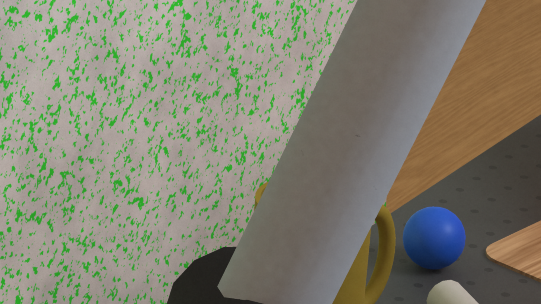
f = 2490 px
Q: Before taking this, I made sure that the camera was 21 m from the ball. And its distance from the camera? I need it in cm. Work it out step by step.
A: 21 m can't be right, so I'll go by the picture.
Actual size ≈ 3.9 cm
Endpoints: (402, 238), (465, 238)
Apparent size = 465 - 402 = 63 px
Distance = focal length * actual size / apparent size = 2490 * 3.9 / 63 = 154.1 cm
